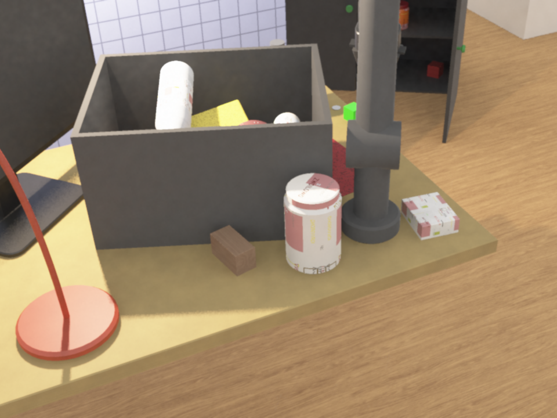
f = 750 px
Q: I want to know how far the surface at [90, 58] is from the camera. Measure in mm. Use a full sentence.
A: The camera is separated from the surface at [90, 58] by 1464 millimetres.
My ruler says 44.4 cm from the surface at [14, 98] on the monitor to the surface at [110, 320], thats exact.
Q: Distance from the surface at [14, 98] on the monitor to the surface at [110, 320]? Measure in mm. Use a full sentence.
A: The Euclidean distance from the surface at [14, 98] on the monitor to the surface at [110, 320] measures 444 millimetres.
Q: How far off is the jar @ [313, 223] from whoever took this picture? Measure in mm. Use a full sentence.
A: The distance between the lens and the jar @ [313, 223] is 1138 millimetres.
